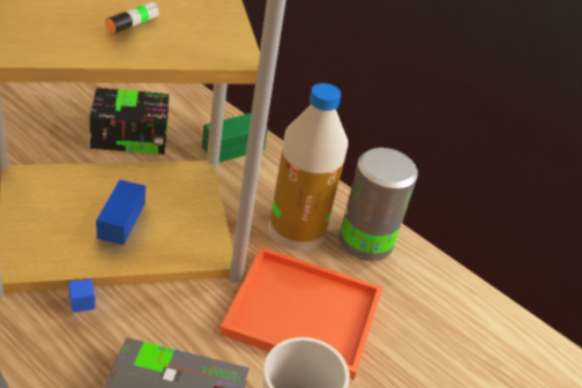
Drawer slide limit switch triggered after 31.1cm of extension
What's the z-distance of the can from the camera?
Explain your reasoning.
Physical size: about 13.2 cm
Endpoints: (358, 259), (393, 150)
Size in pixels = sqrt((393 - 358)^2 + (259 - 150)^2) = 114 px
Focal length: about 780 px
Depth = focal length * physical size / size in pixels = 780 * 13.2 / 114 = 90.3 cm
